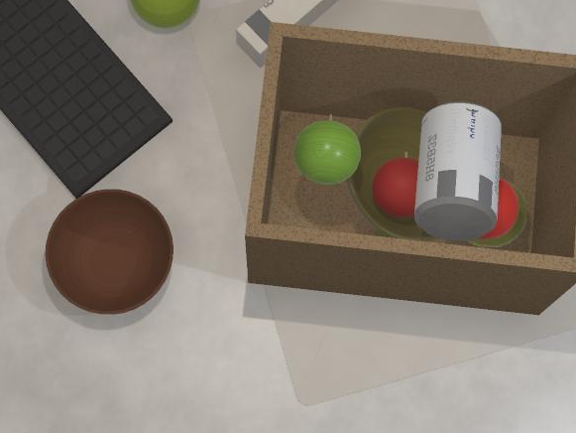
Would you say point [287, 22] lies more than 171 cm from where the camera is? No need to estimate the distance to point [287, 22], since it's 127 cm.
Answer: No.
